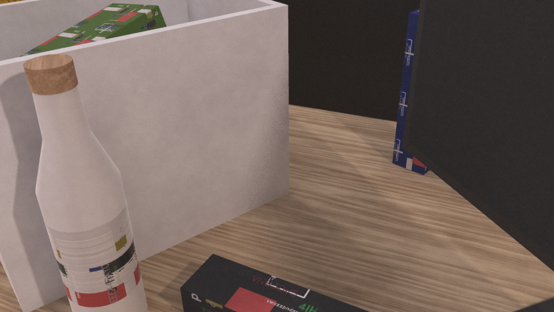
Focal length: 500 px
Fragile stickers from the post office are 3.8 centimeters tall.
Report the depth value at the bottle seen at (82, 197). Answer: 35 centimeters.
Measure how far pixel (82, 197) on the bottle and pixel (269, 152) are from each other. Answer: 24.3 centimeters.
